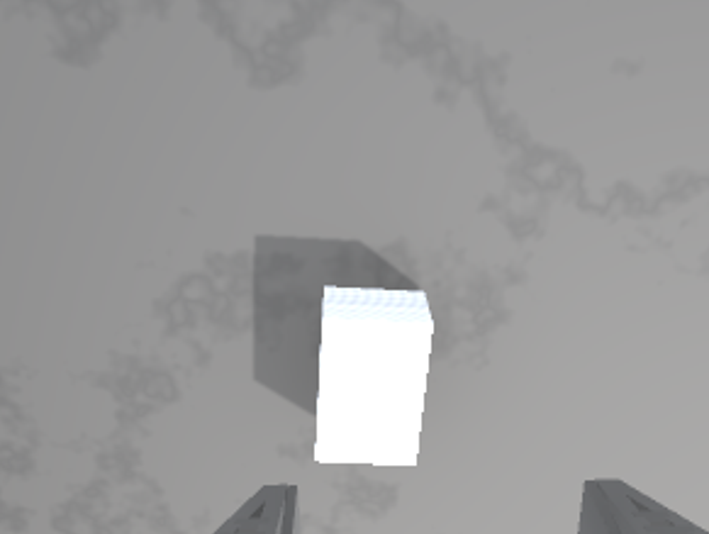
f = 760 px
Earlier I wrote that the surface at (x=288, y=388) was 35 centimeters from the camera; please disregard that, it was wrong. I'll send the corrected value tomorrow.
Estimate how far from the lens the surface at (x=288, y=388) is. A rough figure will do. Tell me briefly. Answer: 21 centimeters or so.
